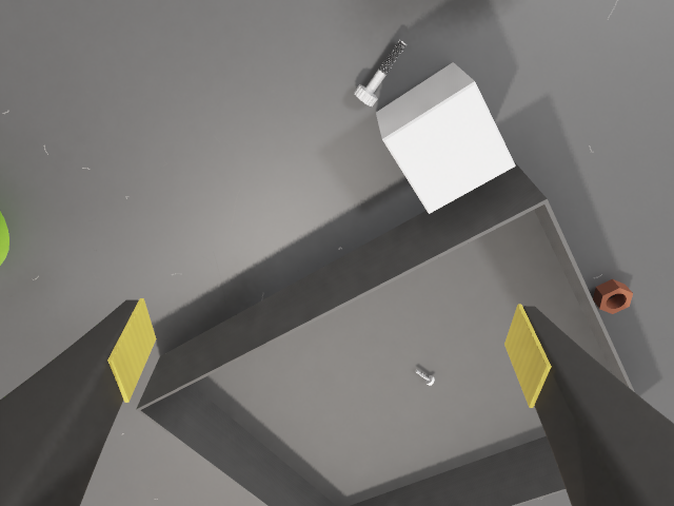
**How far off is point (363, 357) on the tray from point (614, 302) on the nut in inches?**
7 inches

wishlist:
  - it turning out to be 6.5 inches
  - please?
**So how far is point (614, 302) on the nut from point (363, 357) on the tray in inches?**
They're about 7 inches apart.

